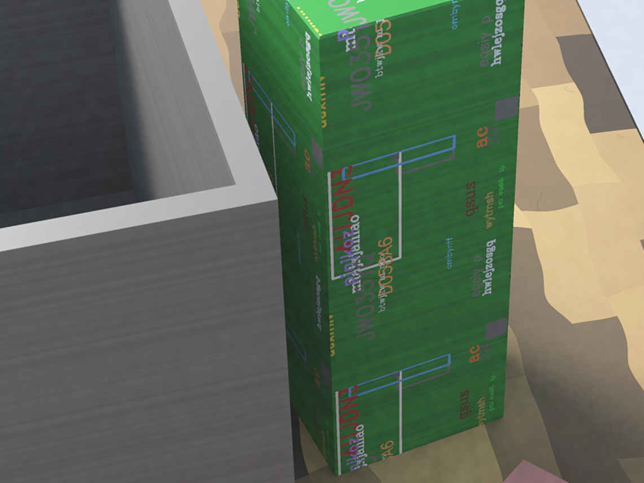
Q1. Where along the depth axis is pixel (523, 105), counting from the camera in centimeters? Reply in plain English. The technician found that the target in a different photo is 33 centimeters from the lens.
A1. In camera coordinates, pixel (523, 105) has a depth of 86.7 cm.

